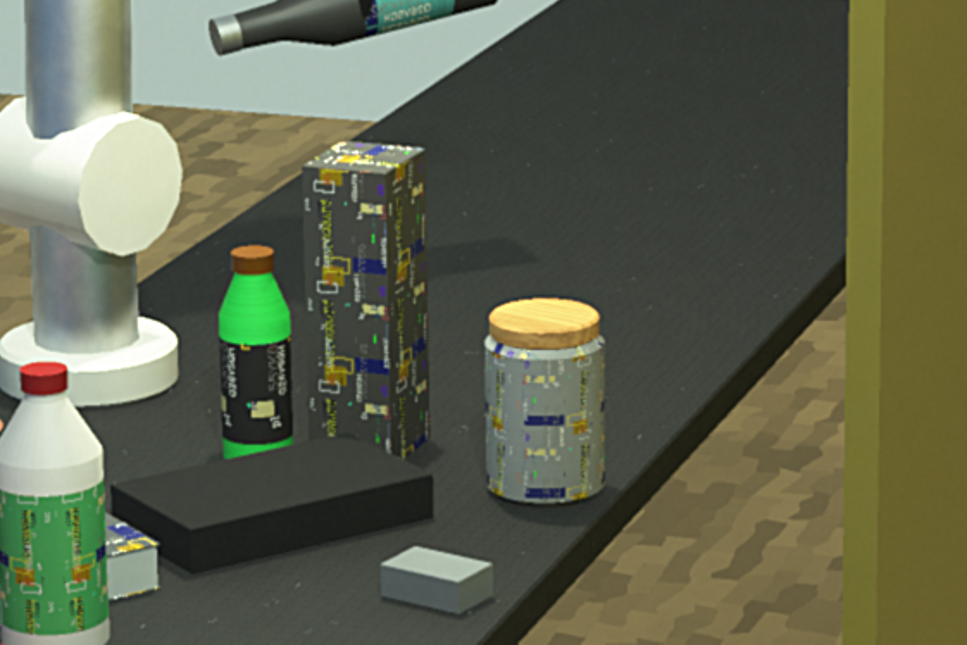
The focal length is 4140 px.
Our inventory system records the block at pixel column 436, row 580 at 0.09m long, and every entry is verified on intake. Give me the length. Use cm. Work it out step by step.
True span ≈ 9.0 cm (from the question)
So the length is 9.0 cm.
